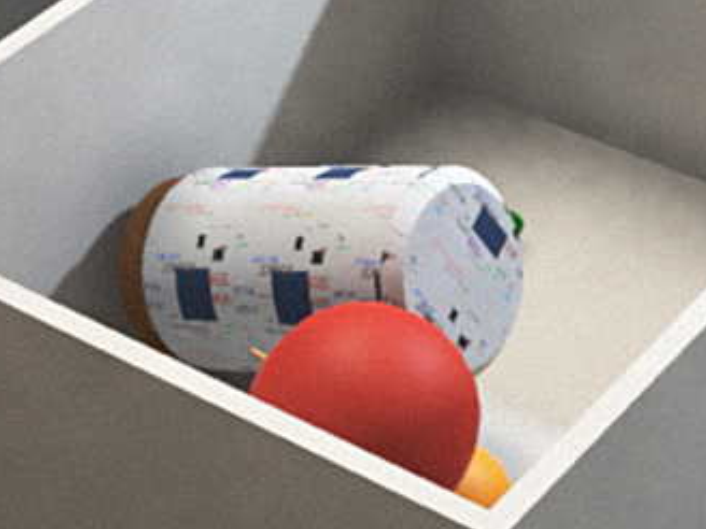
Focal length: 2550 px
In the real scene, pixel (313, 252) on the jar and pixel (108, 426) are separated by 15 cm, point to point.
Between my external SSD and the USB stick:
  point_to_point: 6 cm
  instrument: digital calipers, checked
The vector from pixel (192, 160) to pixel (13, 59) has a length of 14 cm.
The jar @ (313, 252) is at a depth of 96 cm.
